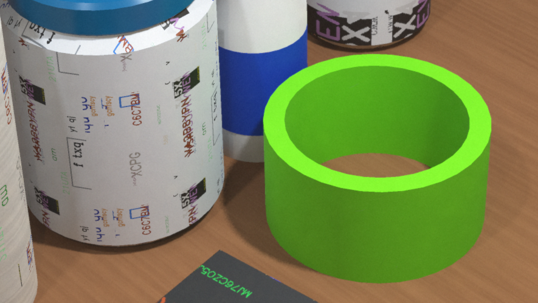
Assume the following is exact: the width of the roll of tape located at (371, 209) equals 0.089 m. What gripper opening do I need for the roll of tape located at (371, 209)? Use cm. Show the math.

Real size ≈ 8.9 cm (from the question)
There's nothing to calculate: the width is 8.9 cm.
